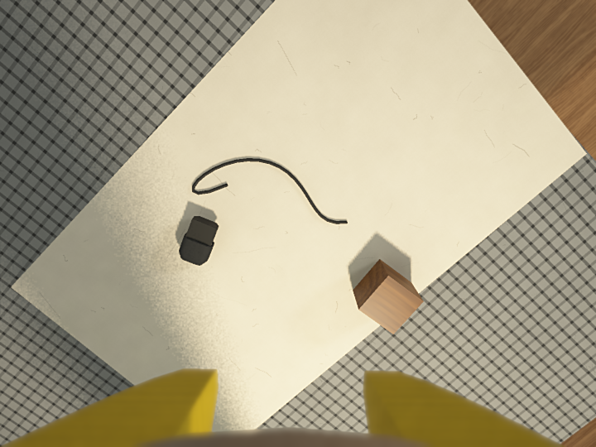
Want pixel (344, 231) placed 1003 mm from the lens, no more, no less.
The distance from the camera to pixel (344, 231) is 396 mm.
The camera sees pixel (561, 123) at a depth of 370 mm.
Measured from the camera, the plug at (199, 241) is 379 mm away.
